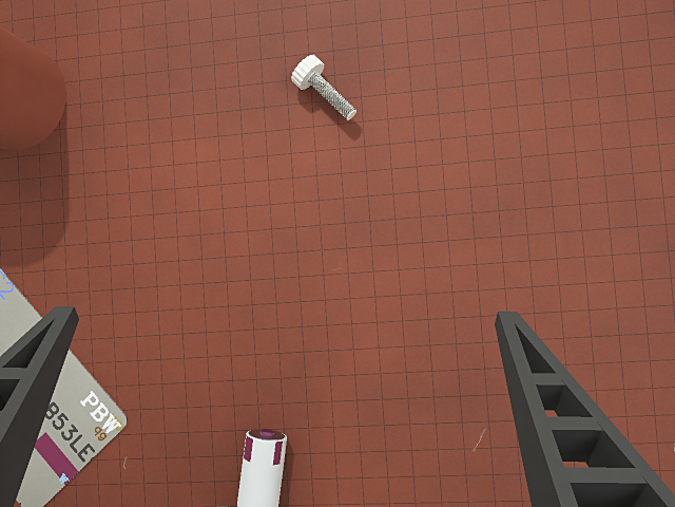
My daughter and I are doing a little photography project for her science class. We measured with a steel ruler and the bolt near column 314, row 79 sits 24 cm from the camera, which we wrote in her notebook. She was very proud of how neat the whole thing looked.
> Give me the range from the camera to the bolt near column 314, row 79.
24 cm
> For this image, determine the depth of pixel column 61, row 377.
25.8 cm
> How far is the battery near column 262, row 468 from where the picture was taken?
23 cm
